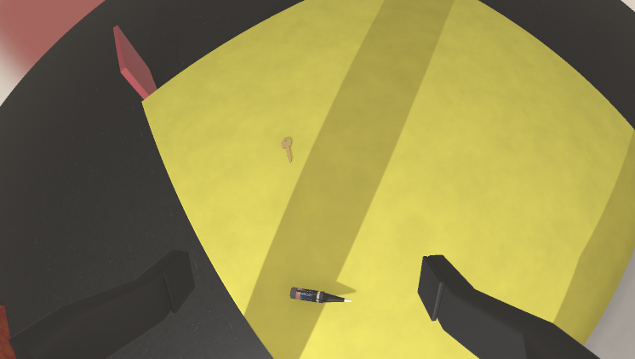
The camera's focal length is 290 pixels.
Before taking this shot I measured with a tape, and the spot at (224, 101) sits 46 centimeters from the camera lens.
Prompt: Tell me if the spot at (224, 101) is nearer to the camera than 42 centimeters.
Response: no

